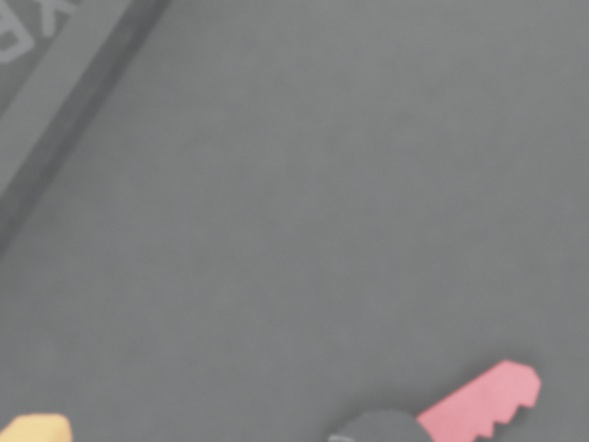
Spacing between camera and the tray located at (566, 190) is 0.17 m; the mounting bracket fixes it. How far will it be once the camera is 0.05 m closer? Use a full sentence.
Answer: It works out to 0.12 m.
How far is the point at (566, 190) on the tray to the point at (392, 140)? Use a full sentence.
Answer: A straight line from the point at (566, 190) on the tray to the point at (392, 140) would be 0.03 m long.
